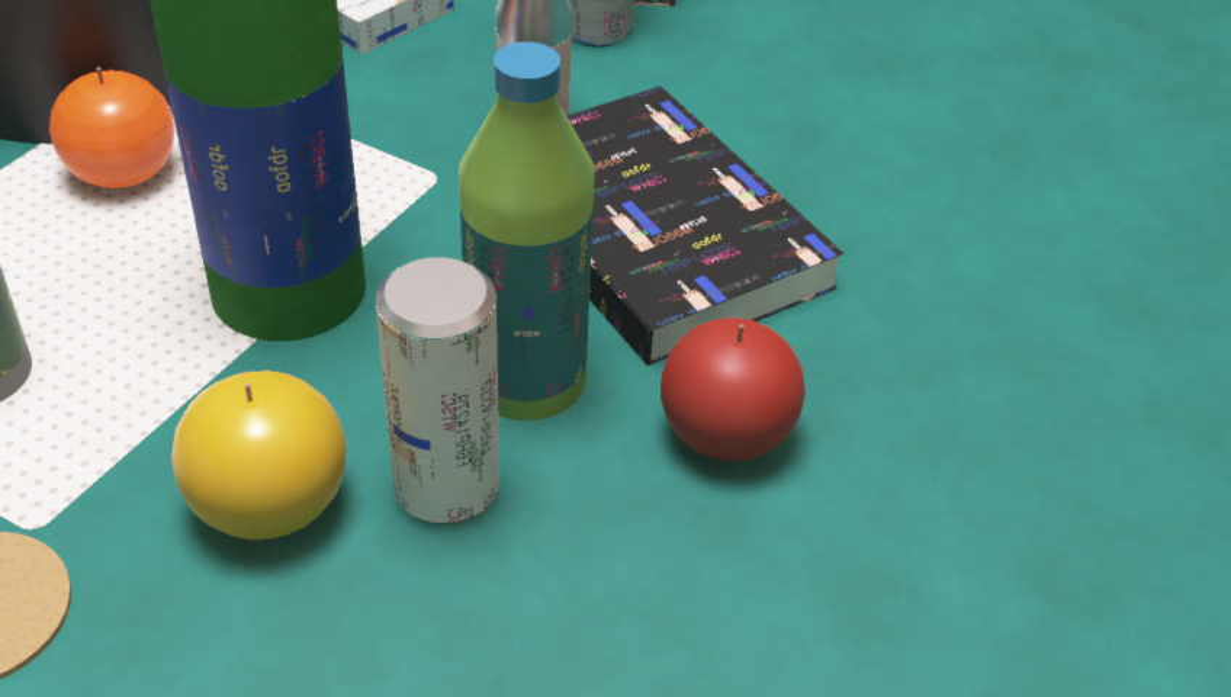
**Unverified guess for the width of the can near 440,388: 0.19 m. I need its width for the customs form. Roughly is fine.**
Somewhere near 0.05 m.

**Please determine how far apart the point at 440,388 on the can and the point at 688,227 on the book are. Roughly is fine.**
~0.25 m

